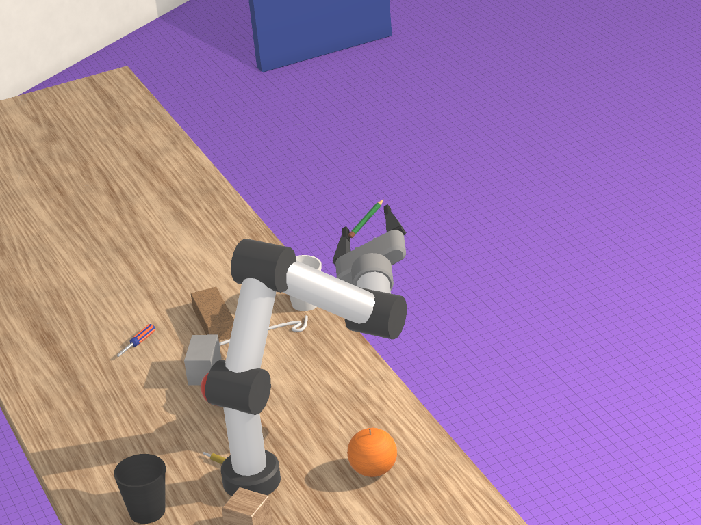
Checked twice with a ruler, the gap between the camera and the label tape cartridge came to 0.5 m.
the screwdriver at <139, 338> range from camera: 3.04 m
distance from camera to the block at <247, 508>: 2.59 m
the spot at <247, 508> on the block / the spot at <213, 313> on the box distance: 0.54 m
